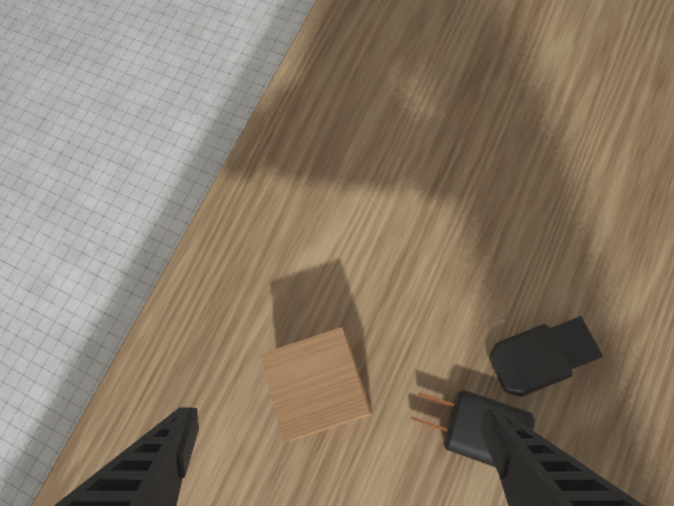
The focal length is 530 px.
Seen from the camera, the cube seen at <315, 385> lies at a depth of 244mm.
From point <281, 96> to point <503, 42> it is 145mm.
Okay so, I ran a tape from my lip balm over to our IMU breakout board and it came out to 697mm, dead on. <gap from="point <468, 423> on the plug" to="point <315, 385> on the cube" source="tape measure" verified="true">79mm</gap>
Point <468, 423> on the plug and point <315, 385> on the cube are 79mm apart.
